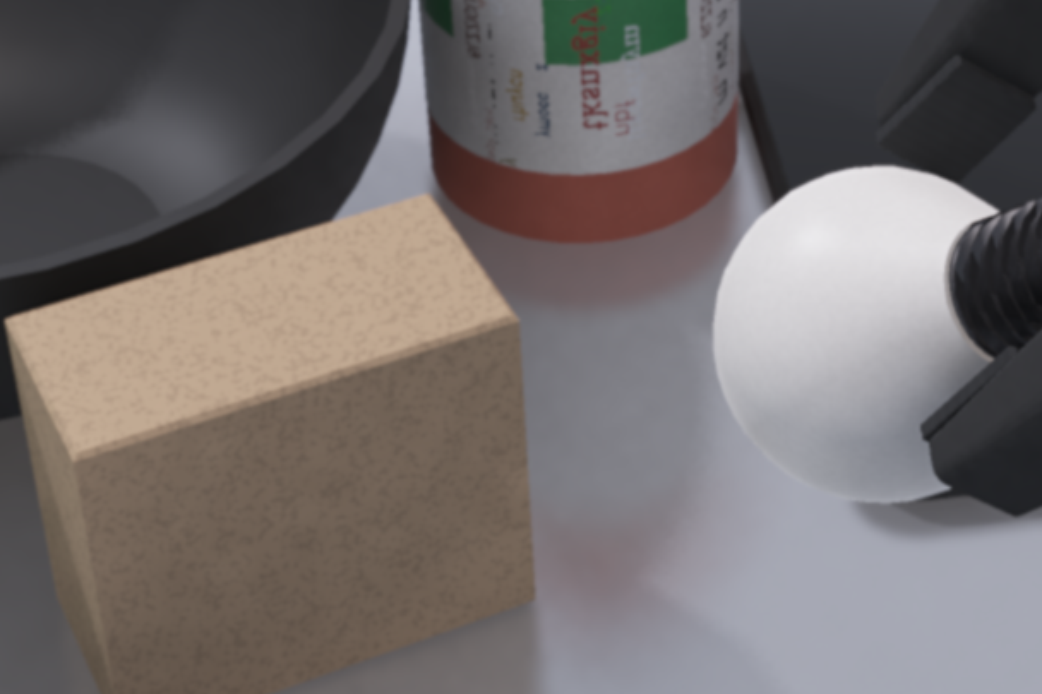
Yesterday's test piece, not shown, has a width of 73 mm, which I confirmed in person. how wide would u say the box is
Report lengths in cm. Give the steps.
Depth: about 42.0 cm
Edges: (46, 537), (523, 396)
Span in pixels = sqrt((523 - 46)^2 + (537 - 396)^2) = 497 px
Focal length: about 2960 px
True span = depth * span in pixels / focal length = 42.0 * 497 / 2960 = 7.1 cm
